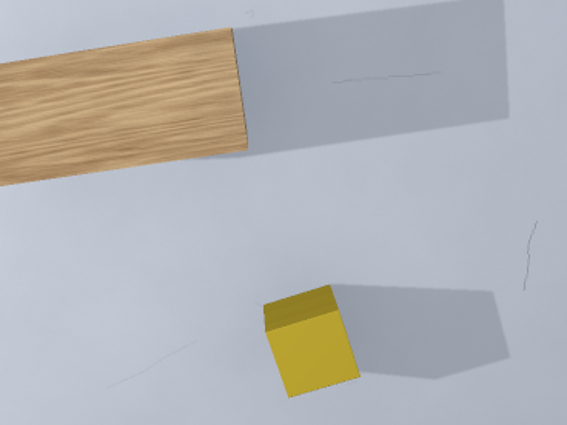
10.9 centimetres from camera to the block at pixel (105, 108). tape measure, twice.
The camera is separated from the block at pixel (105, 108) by 10.9 centimetres.
